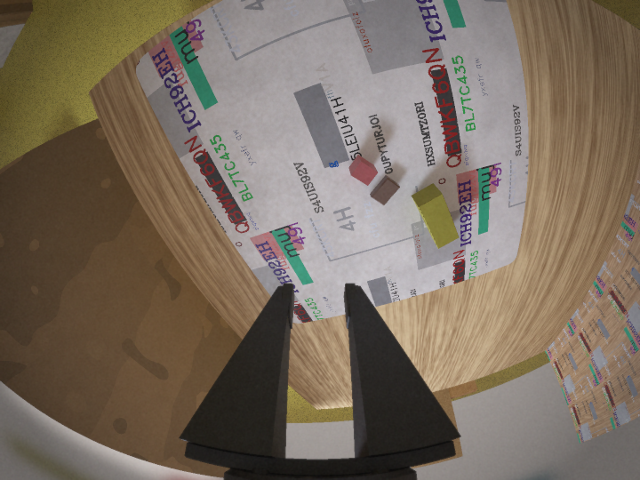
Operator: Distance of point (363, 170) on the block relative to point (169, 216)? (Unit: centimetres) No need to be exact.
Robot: 28 cm
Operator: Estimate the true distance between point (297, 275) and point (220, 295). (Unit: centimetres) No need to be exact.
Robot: 16 cm
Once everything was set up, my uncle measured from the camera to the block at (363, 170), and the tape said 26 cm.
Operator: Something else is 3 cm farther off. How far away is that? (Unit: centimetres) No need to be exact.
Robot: 29 cm
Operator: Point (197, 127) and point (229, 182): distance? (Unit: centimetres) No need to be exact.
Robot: 8 cm
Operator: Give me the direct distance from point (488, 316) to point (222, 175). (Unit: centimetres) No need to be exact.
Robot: 61 cm
